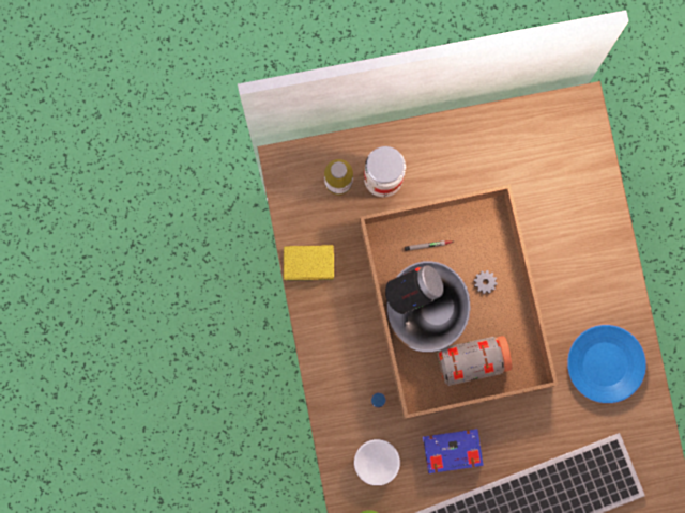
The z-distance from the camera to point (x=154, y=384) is 3.96 meters.
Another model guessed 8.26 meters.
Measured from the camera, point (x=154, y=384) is 3.96 meters away.
